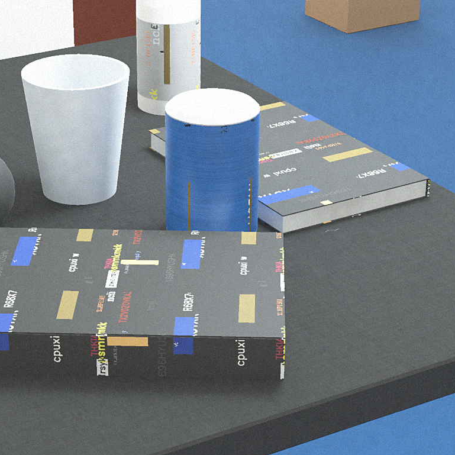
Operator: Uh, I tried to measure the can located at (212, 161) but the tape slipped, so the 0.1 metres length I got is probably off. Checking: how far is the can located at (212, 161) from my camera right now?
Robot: 1.21 metres.
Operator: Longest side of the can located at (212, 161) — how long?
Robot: 0.11 metres.
